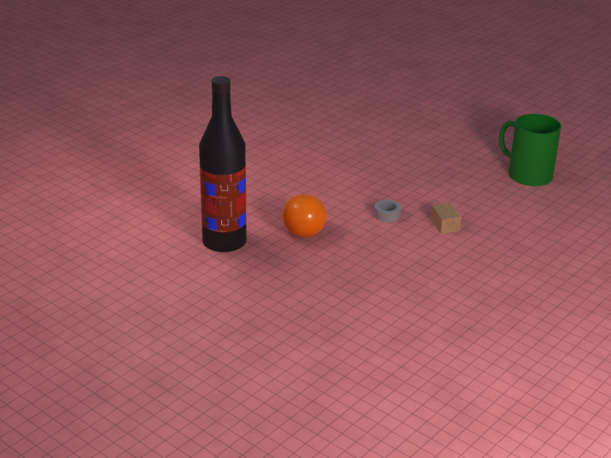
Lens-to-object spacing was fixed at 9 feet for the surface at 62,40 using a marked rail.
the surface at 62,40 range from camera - 9 feet
